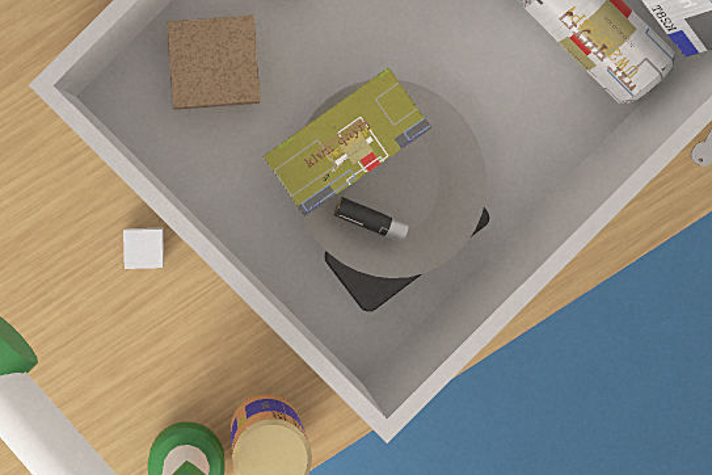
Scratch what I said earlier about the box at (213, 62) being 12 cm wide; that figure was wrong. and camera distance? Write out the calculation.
Physical size ≈ 7.7 cm
Edge pixels: (169, 65), (256, 59)
Size in the image = √((256 − 169)² + (65 − 59)²) = 87 px
Focal length ≈ 1250 px
Depth = focal length × physical size ÷ size in the image = 1250 × 7.7 ÷ 87 = 110.6 cm
